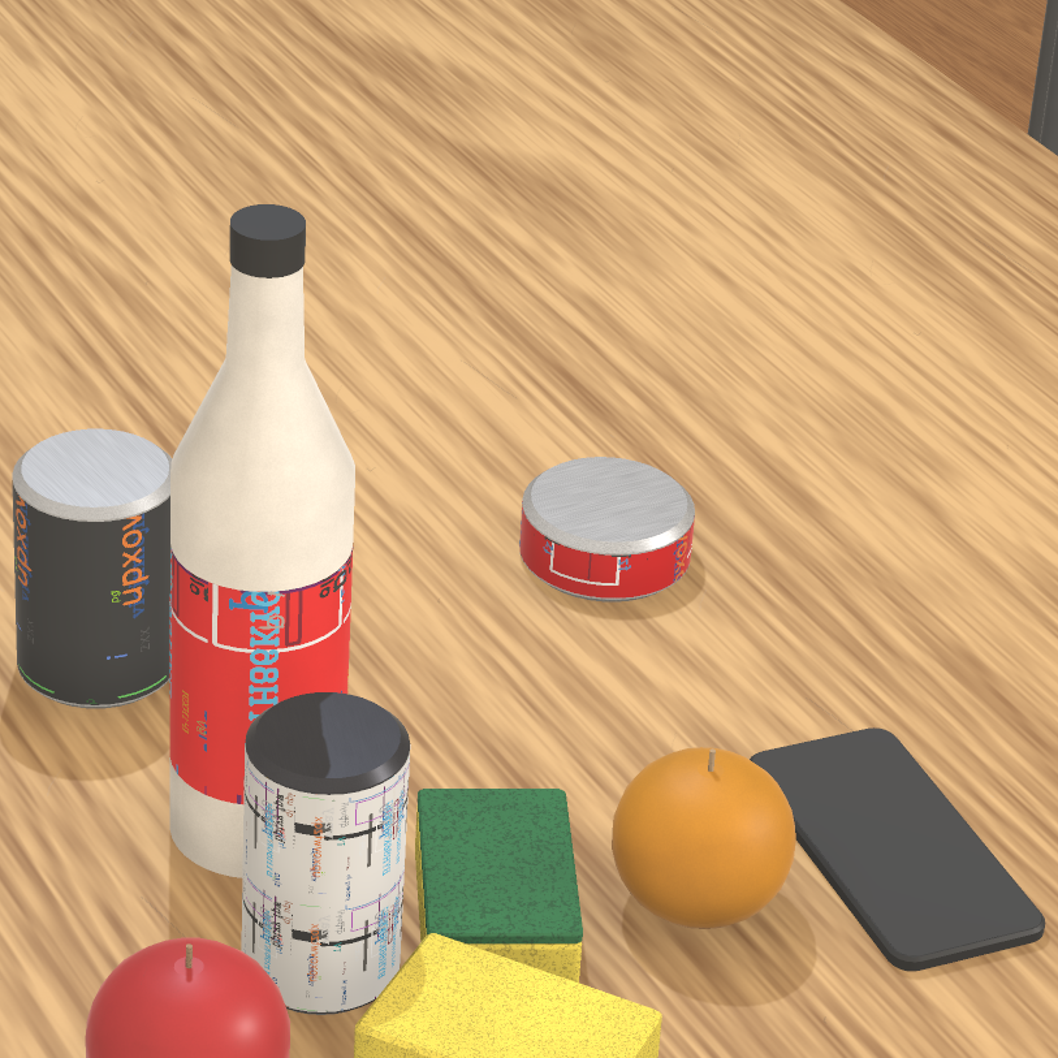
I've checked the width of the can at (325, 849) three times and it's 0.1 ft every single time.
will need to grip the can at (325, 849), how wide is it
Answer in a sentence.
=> The width across the can at (325, 849) works out to 0.1 ft.
